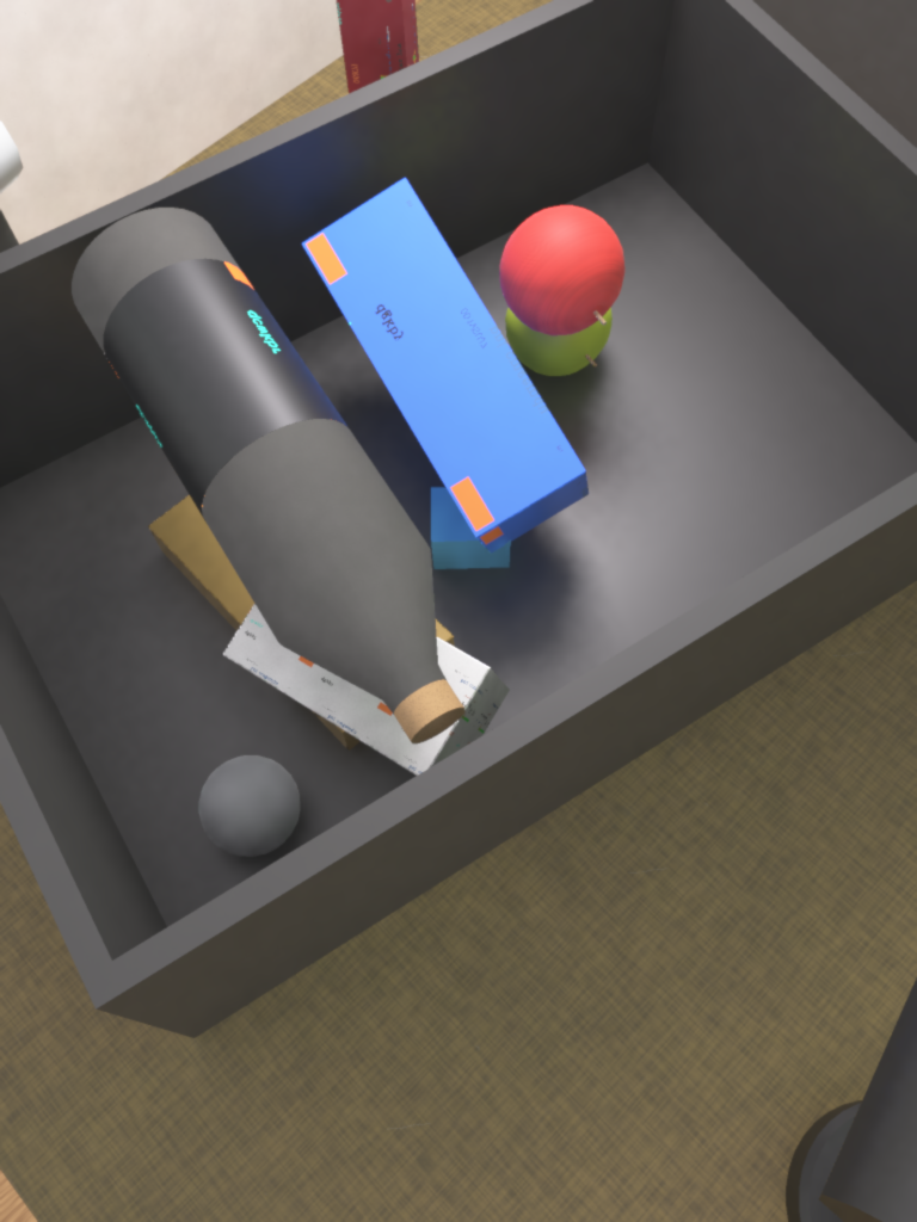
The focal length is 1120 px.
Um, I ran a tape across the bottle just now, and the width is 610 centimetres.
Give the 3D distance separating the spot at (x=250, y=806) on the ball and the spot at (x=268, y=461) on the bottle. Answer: 19.4 centimetres.
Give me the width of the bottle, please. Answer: 610 centimetres can't be right. It looks like about 8.5 centimetres.
